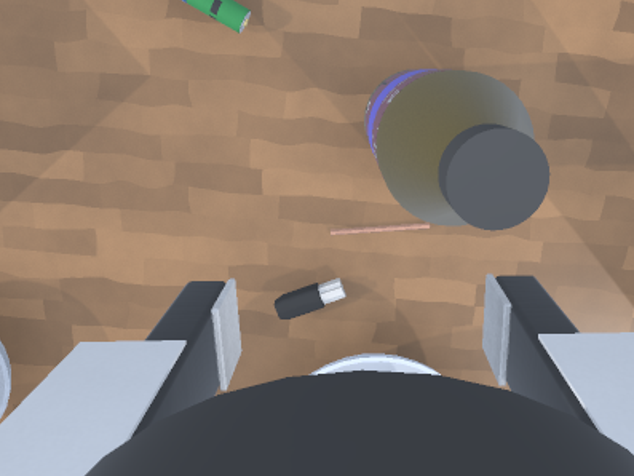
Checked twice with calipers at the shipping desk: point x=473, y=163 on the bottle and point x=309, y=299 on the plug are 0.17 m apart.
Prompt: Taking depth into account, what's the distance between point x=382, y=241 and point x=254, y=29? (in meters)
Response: 0.122

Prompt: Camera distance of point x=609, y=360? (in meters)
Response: 0.071

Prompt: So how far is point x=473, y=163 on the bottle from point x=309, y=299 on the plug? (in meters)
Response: 0.17

